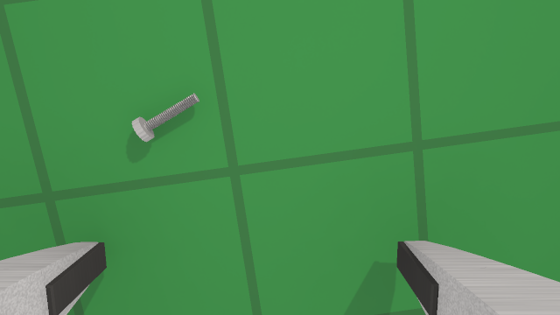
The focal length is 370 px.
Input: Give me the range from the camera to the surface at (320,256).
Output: 12.1 centimeters.
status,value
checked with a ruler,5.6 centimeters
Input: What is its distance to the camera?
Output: 5.6 centimeters.
